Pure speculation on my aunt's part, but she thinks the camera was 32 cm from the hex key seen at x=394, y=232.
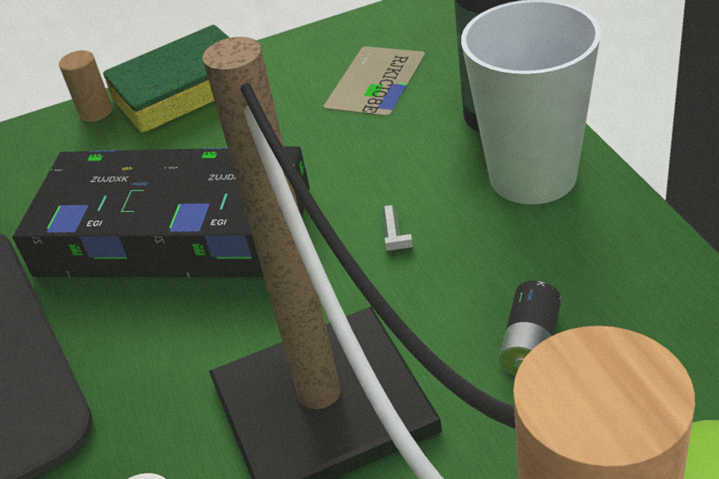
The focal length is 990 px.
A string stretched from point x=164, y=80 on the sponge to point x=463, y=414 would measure 37.7 cm.
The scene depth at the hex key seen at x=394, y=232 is 62.3 cm.
